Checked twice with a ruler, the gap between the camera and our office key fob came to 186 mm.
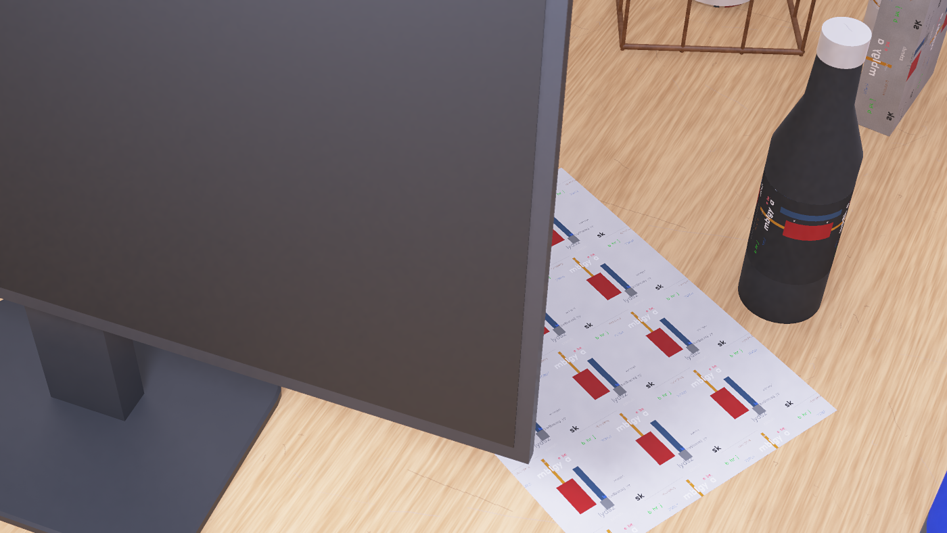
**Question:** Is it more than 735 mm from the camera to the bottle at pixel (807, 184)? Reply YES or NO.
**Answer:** YES

